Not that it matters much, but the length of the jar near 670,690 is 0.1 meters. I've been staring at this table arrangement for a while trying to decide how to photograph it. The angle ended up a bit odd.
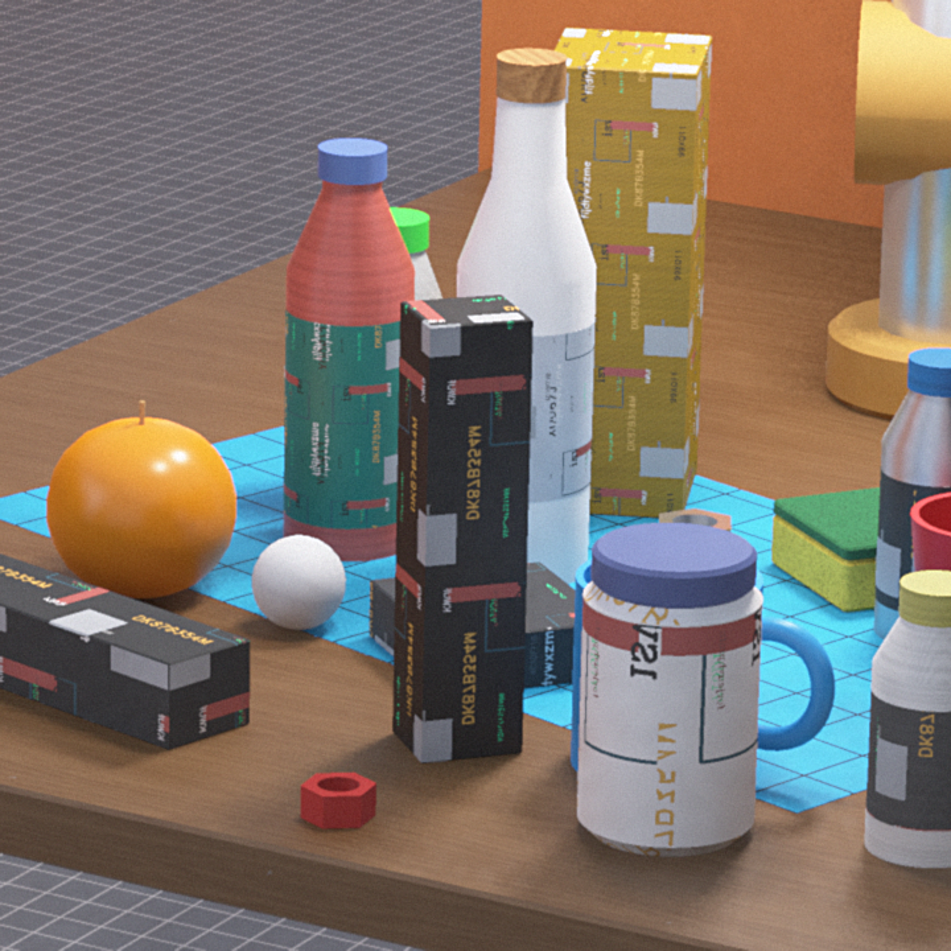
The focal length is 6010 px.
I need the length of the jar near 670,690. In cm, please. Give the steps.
Actual size = 10.0 cm, as given
There's nothing to calculate: the length is 10.0 cm.
